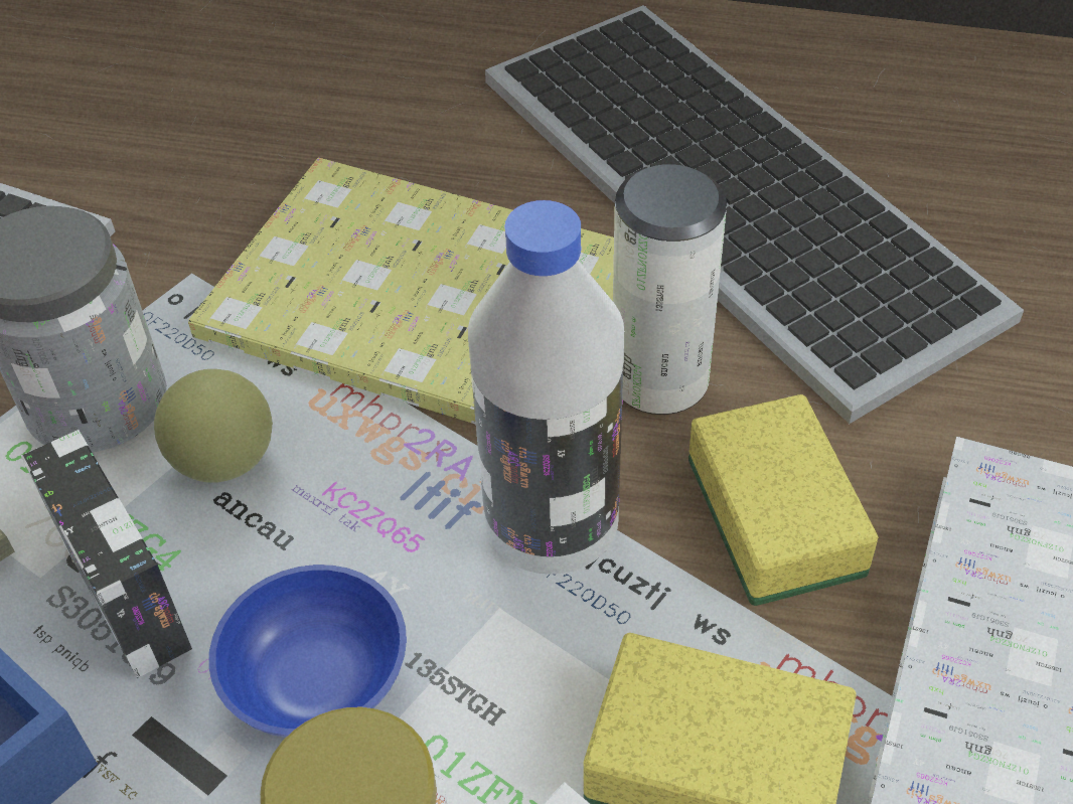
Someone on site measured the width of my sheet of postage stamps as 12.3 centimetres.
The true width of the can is 5.1 centimetres.
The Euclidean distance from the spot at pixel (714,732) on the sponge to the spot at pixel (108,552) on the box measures 26.8 centimetres.
